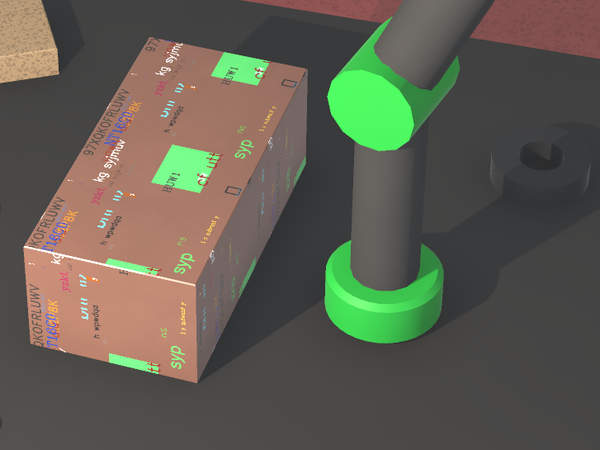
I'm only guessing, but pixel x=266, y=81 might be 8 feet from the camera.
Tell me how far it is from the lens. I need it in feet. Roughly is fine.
6 feet

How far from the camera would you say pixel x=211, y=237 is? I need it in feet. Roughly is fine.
5 feet

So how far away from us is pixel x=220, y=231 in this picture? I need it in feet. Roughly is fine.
5 feet

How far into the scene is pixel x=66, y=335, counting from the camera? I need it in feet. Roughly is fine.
5 feet

